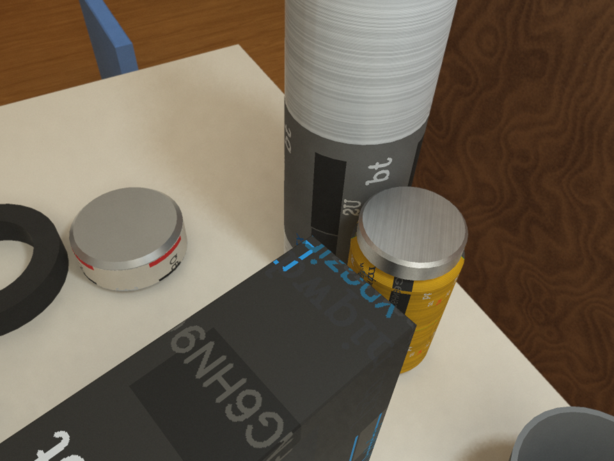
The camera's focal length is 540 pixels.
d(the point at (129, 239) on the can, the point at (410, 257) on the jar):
22 centimetres
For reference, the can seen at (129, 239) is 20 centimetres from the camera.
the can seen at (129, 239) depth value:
20 centimetres
